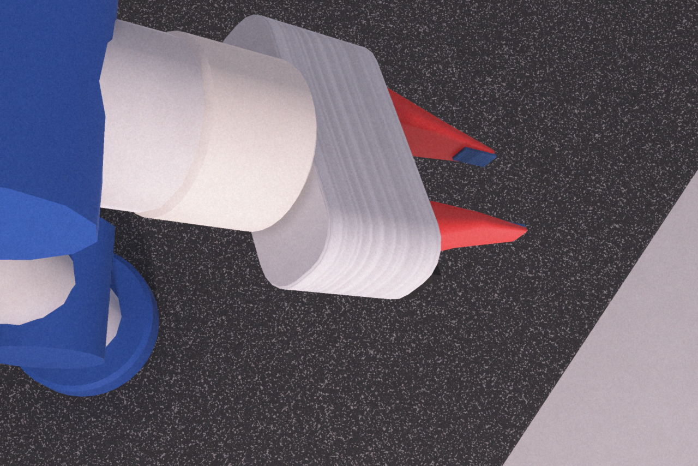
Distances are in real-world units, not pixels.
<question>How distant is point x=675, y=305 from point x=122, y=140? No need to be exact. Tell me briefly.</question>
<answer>The distance from point x=122, y=140 to point x=675, y=305 is 62 in.</answer>
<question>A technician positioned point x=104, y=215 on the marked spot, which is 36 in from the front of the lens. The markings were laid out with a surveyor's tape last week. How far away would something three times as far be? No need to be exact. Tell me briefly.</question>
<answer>That would be 108 in.</answer>
